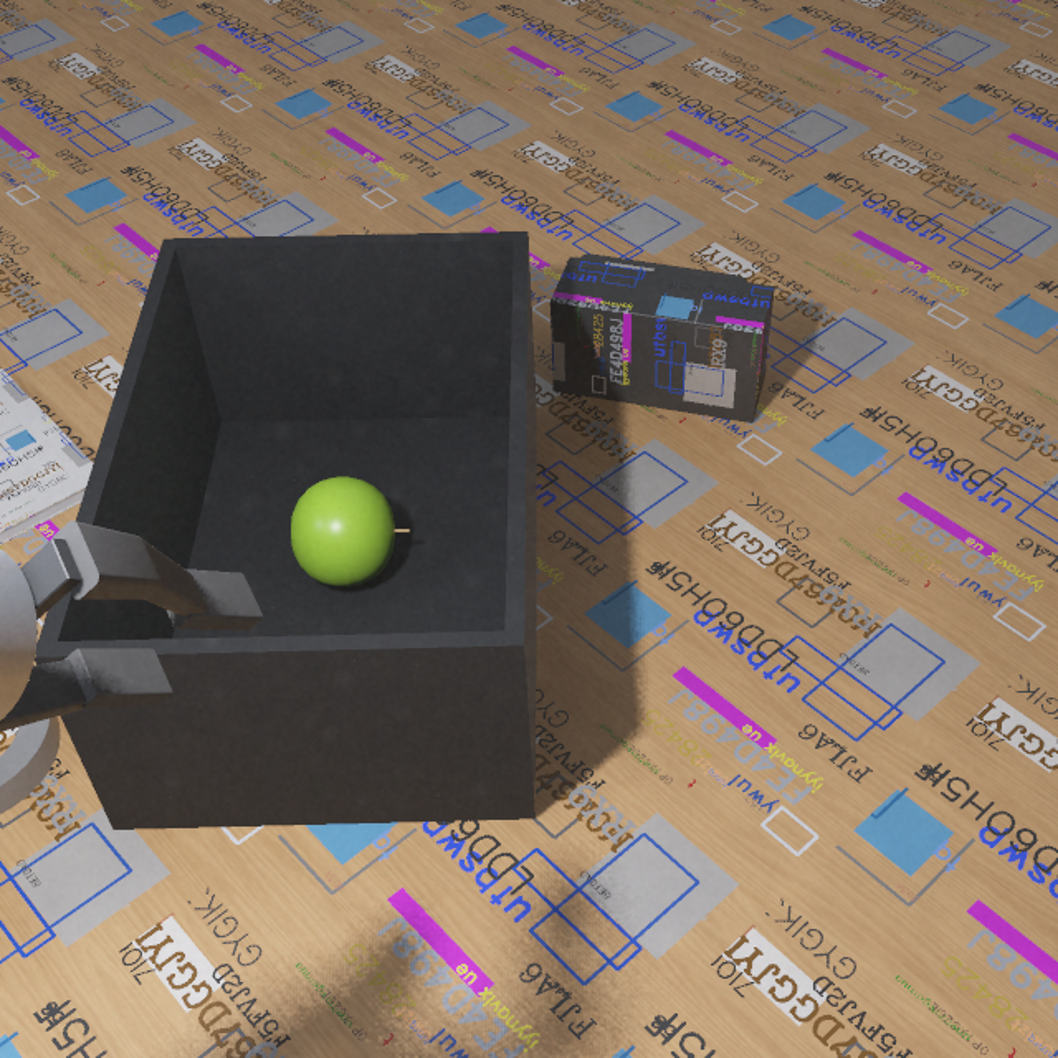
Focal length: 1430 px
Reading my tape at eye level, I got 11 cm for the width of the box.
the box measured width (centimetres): 11
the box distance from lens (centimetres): 112.9
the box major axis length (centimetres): 17.3
